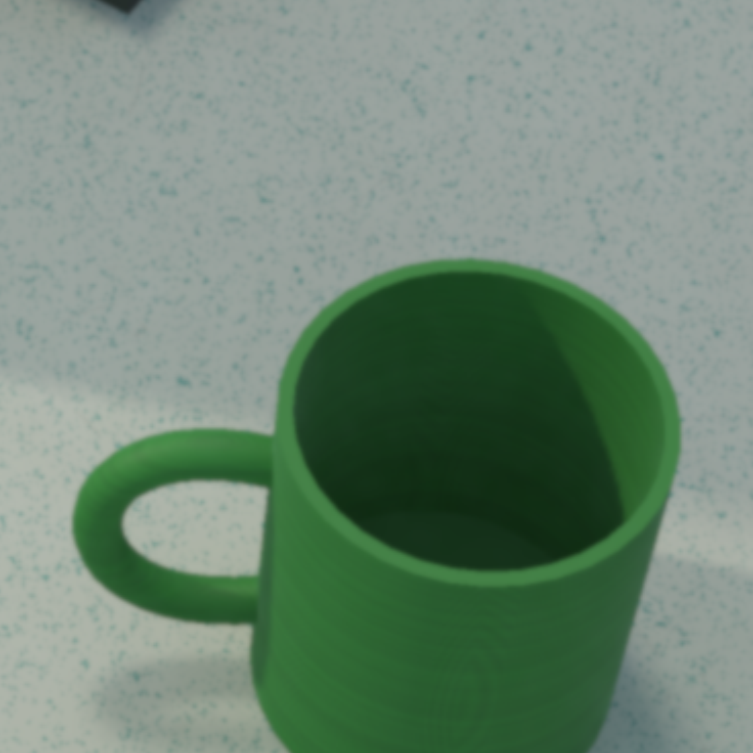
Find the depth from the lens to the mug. Around 70 cm.
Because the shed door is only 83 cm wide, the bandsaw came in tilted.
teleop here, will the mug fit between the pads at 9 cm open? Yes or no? No.
